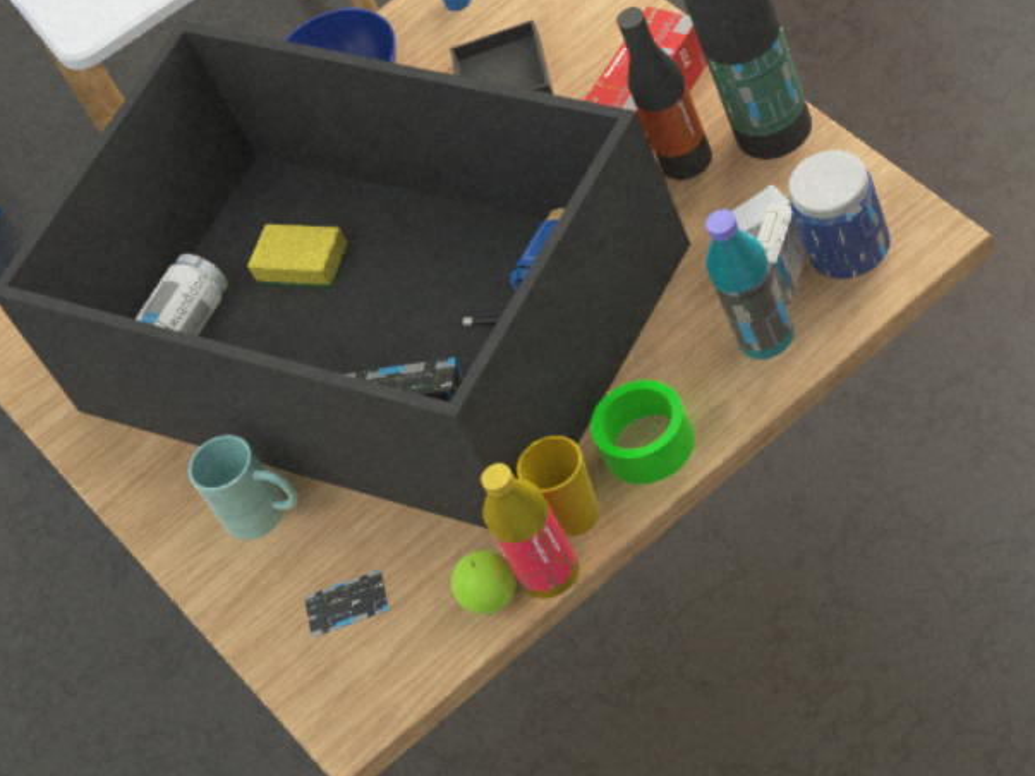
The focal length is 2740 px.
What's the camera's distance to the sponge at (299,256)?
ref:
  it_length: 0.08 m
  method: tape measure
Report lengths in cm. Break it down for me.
Physical size = 8.0 cm (as stated)
Endpoints: (253, 254), (344, 258)
Size in pixels = sqrt((344 - 253)^2 + (258 - 254)^2) = 91 px
Depth = focal length * physical size / size in pixels = 2740 * 8.0 / 91 = 240.9 cm
